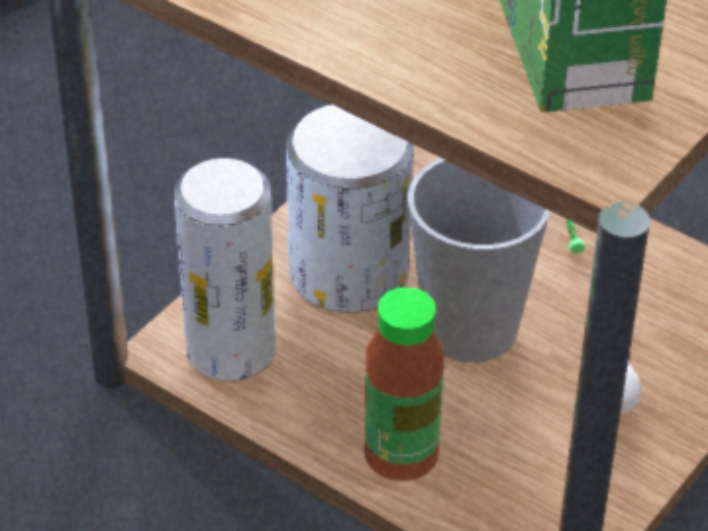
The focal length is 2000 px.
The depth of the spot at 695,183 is 1321 mm.
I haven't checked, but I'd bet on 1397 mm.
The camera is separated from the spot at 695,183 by 1321 mm.
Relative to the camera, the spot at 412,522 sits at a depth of 1099 mm.
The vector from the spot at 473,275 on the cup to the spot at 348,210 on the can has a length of 84 mm.
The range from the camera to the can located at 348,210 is 1148 mm.
